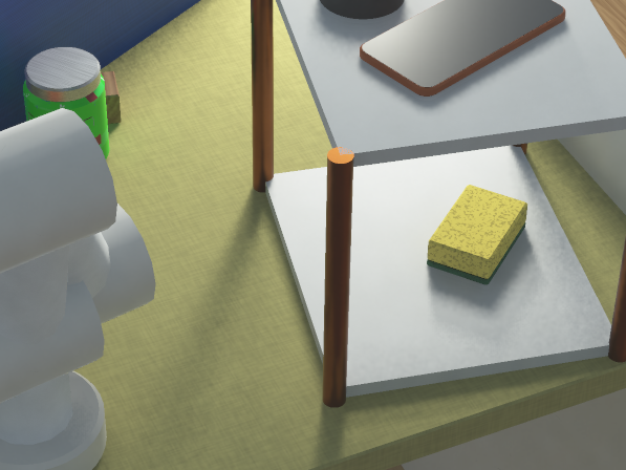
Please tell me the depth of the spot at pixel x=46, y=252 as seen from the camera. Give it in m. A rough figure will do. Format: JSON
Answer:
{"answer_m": 1.3}
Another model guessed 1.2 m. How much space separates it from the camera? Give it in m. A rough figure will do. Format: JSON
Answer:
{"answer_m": 1.3}
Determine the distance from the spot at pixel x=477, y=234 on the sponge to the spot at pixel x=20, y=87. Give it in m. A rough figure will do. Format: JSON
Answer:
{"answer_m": 0.5}
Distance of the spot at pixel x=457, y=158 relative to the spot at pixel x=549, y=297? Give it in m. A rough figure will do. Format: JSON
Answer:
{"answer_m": 0.2}
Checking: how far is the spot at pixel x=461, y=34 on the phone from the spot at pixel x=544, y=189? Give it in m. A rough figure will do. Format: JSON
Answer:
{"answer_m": 0.3}
